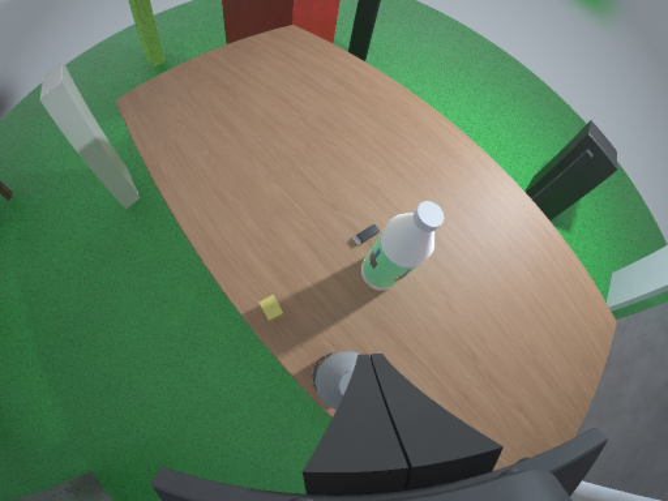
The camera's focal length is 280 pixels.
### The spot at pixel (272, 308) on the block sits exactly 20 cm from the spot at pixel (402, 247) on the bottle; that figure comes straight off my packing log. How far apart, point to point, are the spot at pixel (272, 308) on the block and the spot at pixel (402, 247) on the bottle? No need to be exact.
Straight line: 20 cm.

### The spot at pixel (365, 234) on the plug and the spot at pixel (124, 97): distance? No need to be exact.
It comes to 79 cm.

